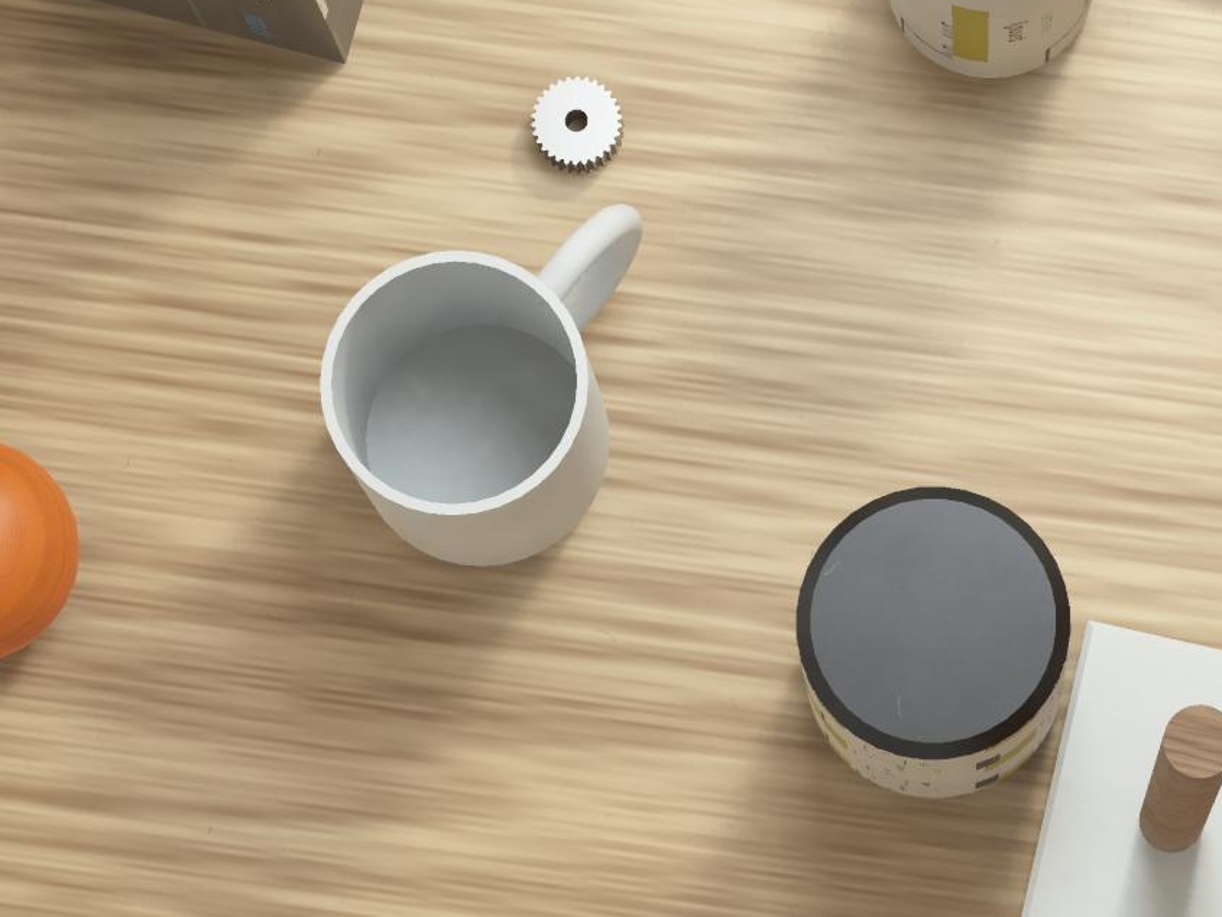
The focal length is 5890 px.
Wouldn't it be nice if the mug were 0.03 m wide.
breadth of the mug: 0.08 m.
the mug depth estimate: 1.7 m.
